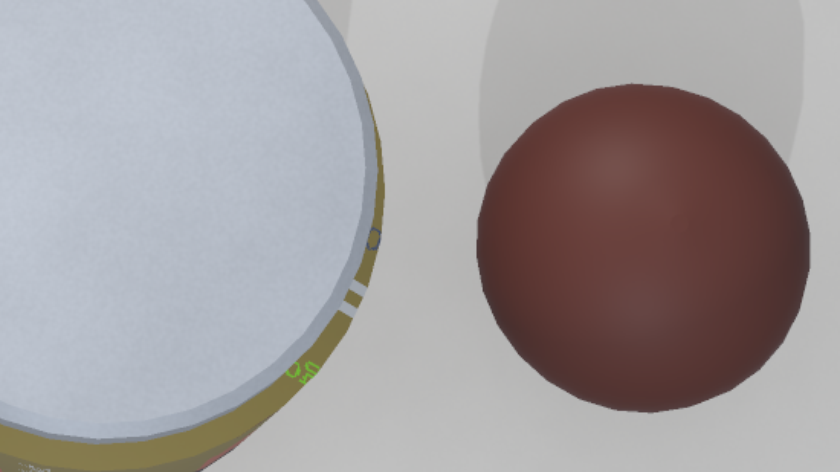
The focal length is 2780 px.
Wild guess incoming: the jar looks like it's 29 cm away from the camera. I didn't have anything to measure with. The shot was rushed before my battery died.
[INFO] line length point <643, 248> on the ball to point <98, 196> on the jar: 11.1 cm.
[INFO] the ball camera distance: 45.5 cm.
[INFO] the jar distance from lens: 39.1 cm.
